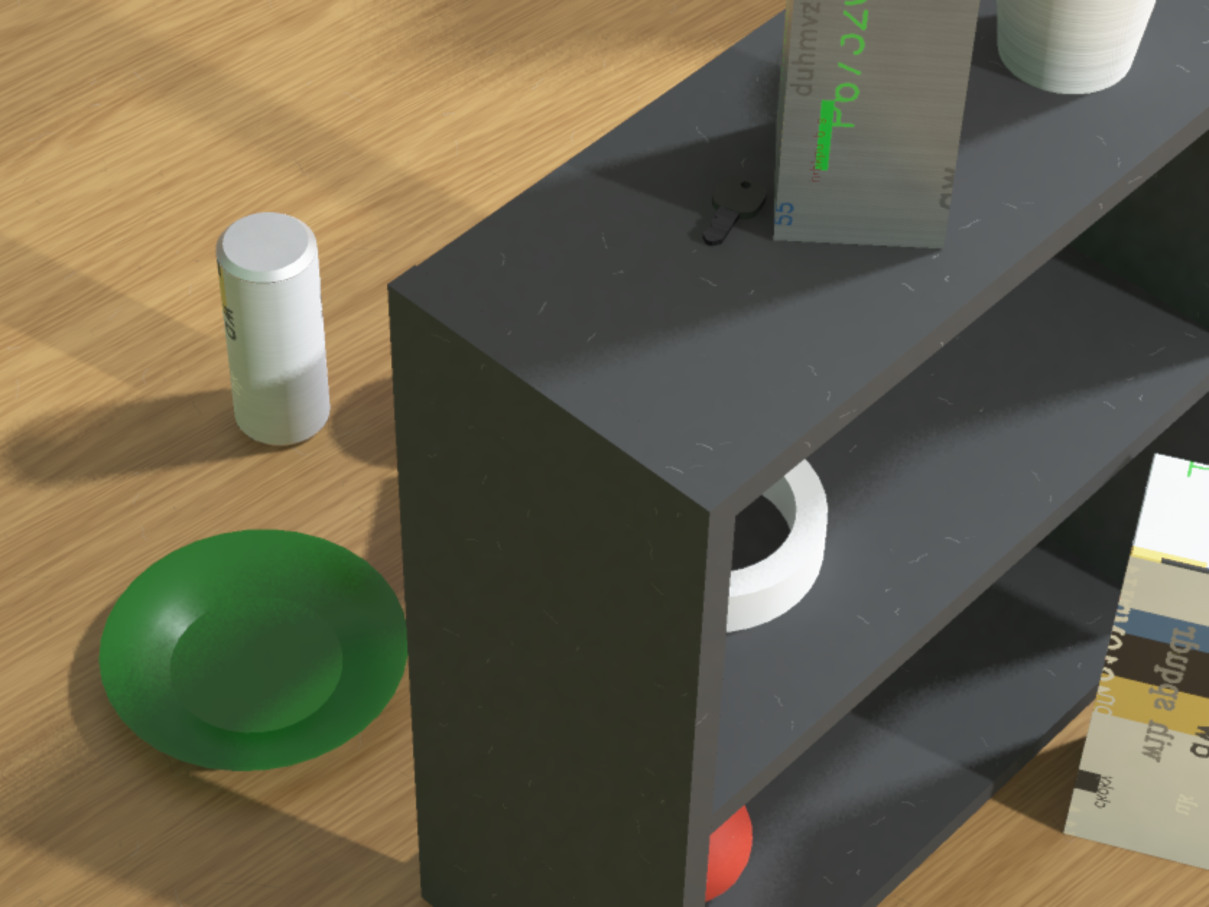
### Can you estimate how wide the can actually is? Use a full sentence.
In reality, the can is 0.05 m wide.

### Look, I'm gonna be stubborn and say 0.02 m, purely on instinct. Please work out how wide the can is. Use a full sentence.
The span of the can from edge to edge is 0.05 m.

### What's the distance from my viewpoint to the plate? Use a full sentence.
The depth at the plate is 1.5 m.

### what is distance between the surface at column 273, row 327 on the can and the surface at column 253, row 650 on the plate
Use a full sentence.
The segment joining the surface at column 273, row 327 on the can and the surface at column 253, row 650 on the plate has a length of 0.17 m.

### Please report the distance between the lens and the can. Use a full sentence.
Relative to the camera, the can sits at a depth of 1.53 m.

